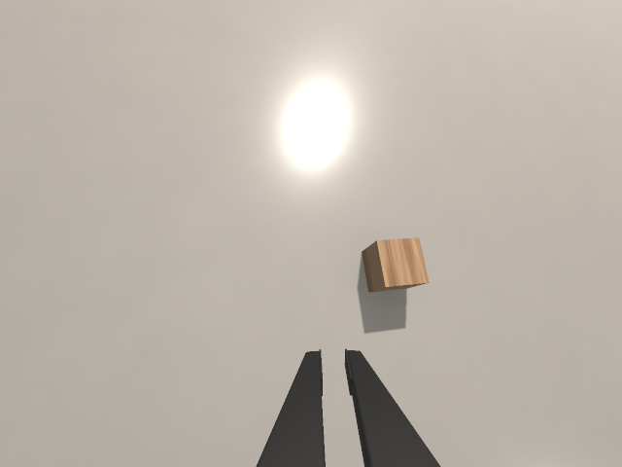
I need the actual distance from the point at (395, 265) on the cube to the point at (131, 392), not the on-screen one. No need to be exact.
0.2 metres

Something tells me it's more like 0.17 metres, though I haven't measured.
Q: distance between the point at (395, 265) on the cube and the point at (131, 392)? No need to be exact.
0.2 metres

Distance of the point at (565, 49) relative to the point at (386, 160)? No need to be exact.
0.33 metres

